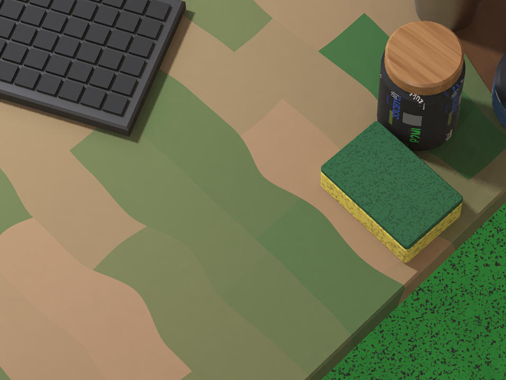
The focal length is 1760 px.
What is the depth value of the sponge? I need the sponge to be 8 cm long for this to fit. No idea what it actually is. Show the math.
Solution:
Actual span: about 10.0 cm
Edge pixels: (344, 147), (438, 234)
Span in the image = sqrt((438 - 344)^2 + (234 - 147)^2) = 128 px
Depth = focal length * actual span / span in the image = 1760 * 10.0 / 128 = 137.5 cm
